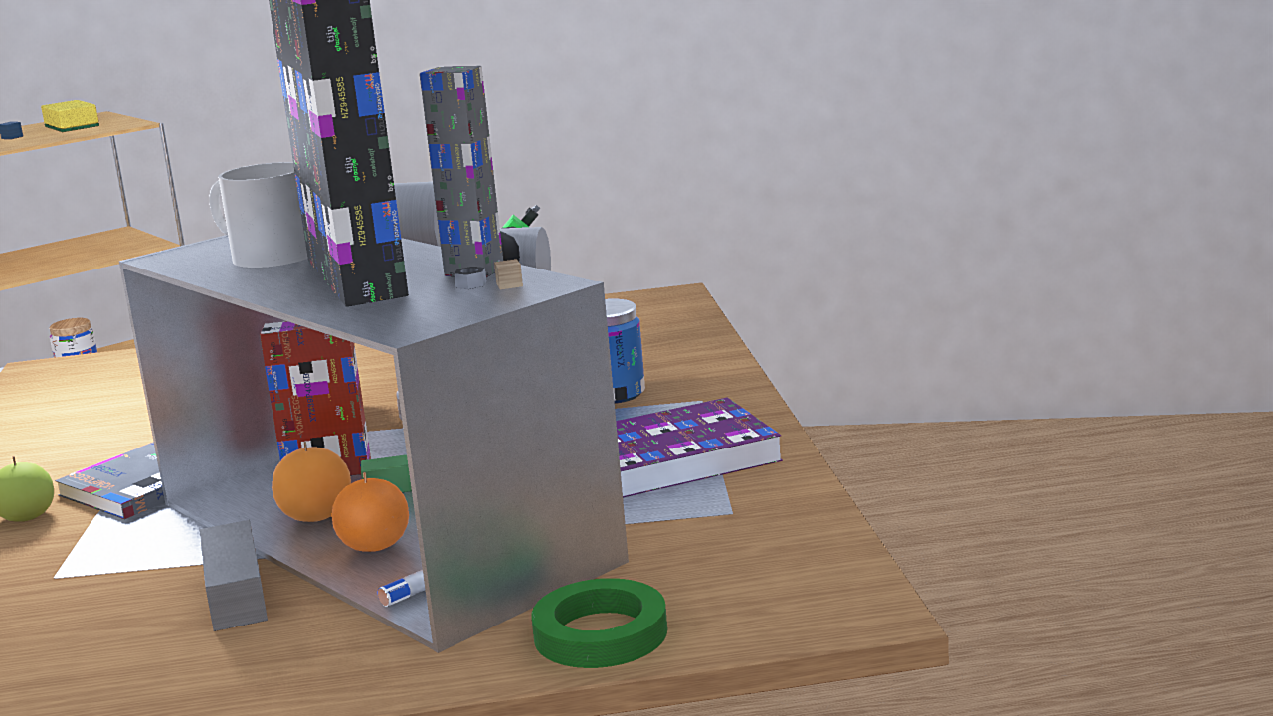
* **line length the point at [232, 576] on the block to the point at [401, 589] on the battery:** 0.15 m
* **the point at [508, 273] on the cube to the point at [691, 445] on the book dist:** 0.36 m
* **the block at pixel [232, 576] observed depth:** 1.39 m
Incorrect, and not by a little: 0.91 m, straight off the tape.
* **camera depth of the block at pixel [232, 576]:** 0.91 m
